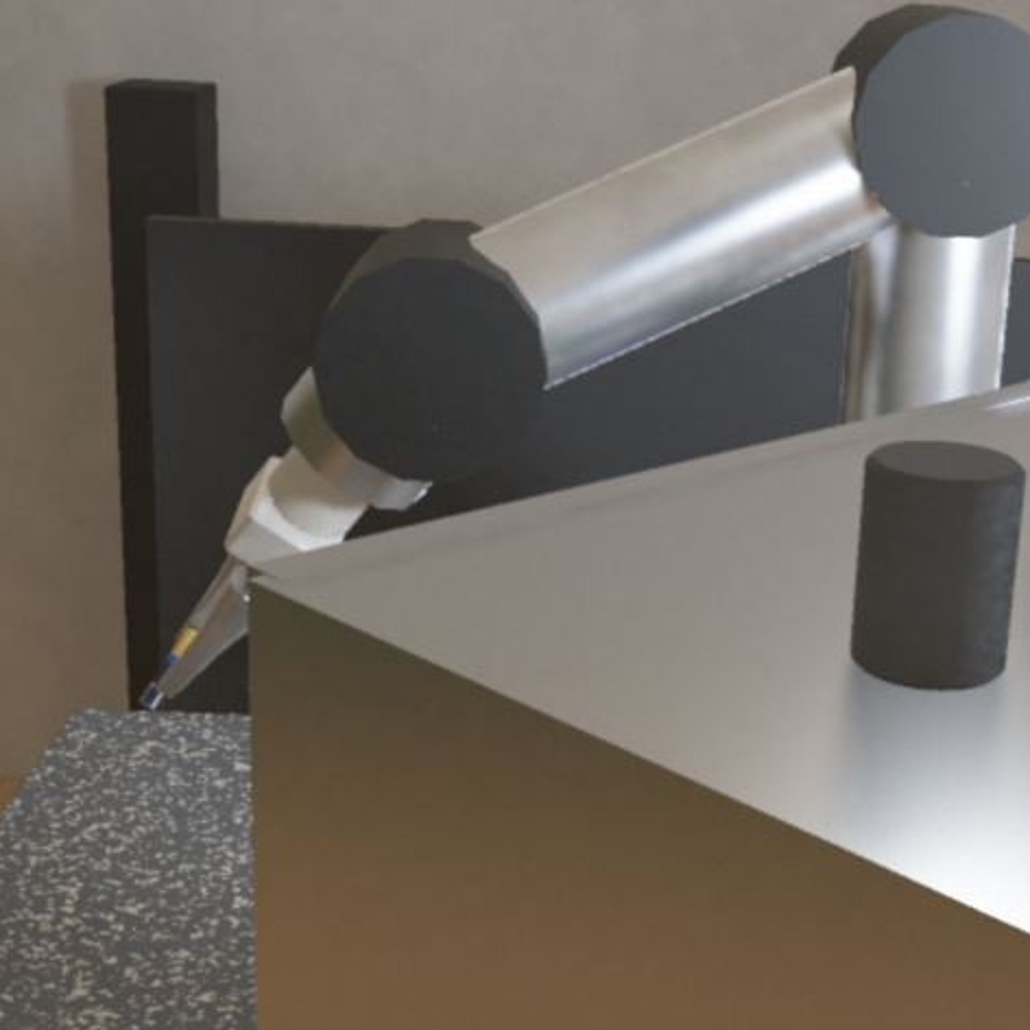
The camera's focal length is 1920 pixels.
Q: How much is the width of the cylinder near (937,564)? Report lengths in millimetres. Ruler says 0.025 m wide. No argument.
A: 25 mm, going by the figure you gave.
